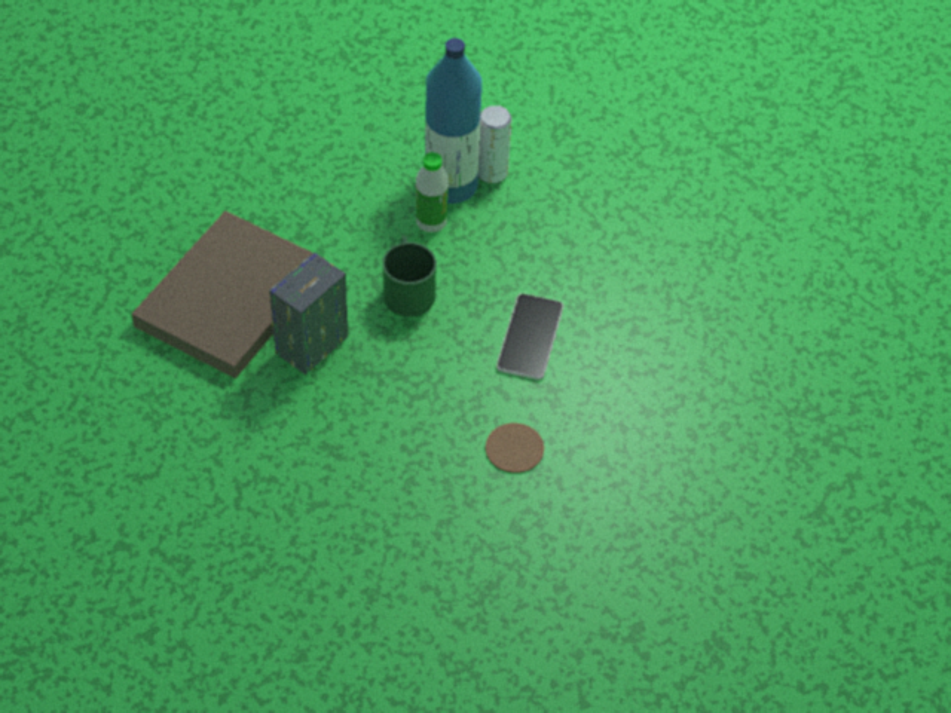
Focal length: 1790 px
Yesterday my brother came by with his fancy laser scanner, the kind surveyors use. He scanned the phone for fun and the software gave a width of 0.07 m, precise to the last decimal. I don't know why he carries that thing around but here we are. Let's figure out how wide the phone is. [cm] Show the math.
Physical size: about 7.0 cm (given)
Answer: 7.0 cm
